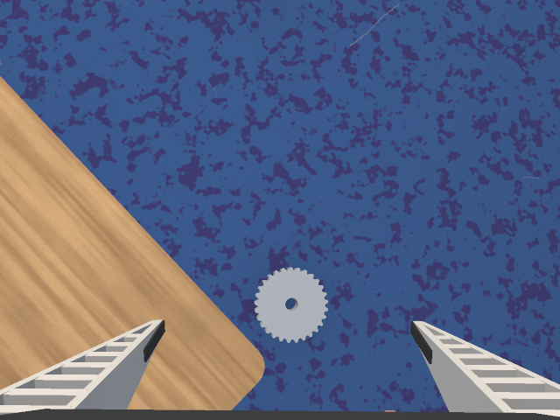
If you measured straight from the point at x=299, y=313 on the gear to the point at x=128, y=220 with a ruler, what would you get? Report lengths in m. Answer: 0.099
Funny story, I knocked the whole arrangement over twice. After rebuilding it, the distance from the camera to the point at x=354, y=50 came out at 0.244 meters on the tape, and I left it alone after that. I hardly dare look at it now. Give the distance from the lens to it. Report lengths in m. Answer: 0.244
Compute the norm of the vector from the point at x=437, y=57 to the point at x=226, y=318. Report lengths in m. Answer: 0.193
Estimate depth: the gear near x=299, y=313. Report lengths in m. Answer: 0.205
